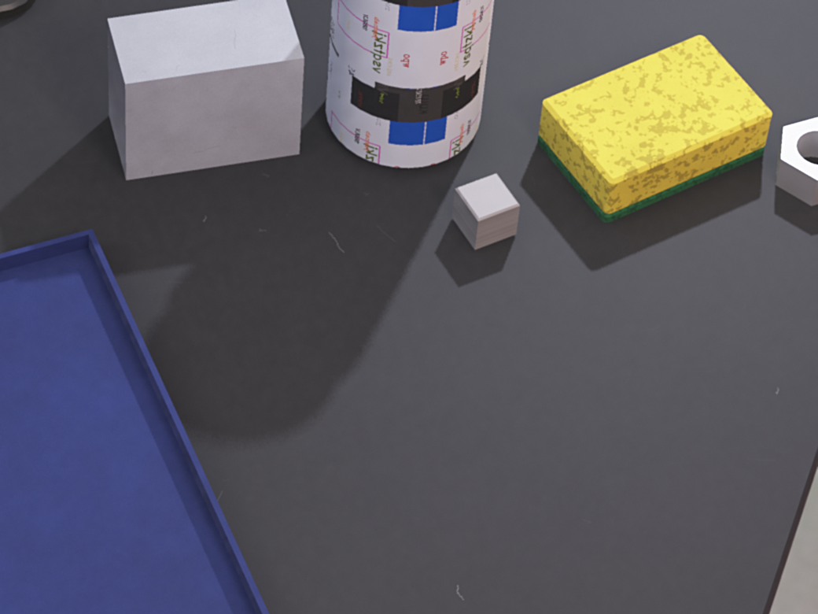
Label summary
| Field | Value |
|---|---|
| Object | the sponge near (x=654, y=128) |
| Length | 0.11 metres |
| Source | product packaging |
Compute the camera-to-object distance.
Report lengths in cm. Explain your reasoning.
True size ~ 11.0 cm (given)
Edge pixels: (558, 168), (748, 86)
Apparent size = sqrt((748 - 558)**2 + (168 - 86)**2) = 207 px
Focal length ~ 3260 px
Distance from the camera = focal length * true size / apparent size = 3260 * 11.0 / 207 = 173.2 cm
